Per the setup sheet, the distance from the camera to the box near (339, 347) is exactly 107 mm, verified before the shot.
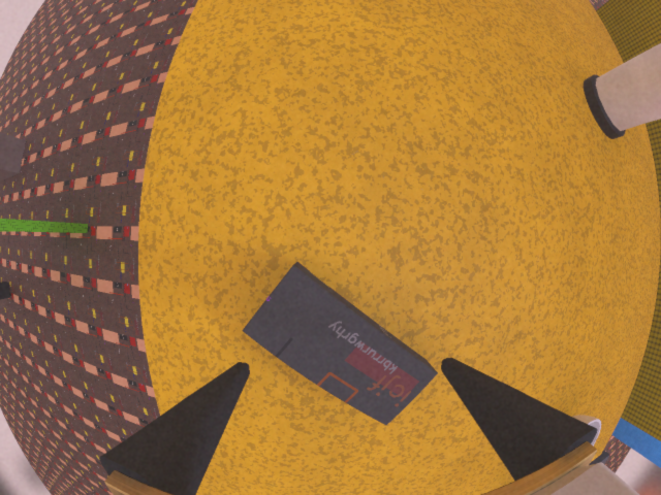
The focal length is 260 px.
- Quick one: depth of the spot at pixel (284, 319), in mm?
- approx. 106 mm
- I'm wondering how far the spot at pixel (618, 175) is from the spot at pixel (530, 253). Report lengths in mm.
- approx. 163 mm
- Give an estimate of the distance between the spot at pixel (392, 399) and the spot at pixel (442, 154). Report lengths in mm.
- approx. 127 mm
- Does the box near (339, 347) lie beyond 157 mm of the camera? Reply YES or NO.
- NO
